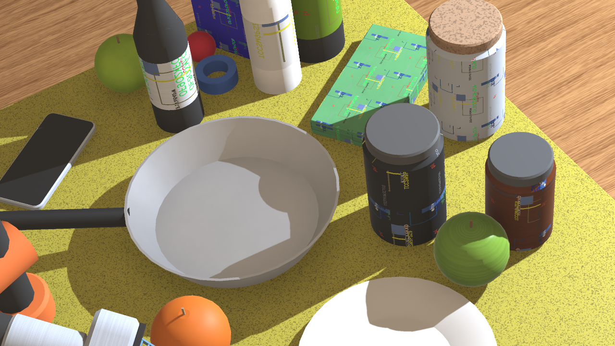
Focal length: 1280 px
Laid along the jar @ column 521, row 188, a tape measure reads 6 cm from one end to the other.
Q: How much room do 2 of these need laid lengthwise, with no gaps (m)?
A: That comes to 0.12 m.
